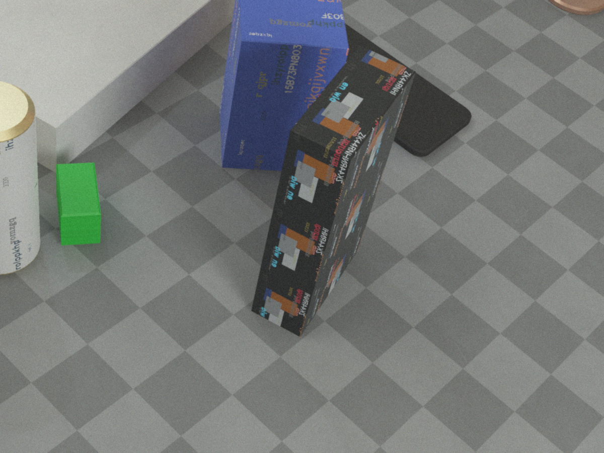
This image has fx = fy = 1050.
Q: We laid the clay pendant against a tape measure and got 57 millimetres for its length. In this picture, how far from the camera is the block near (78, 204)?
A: 717 millimetres
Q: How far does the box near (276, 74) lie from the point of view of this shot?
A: 738 millimetres
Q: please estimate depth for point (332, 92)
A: 618 millimetres
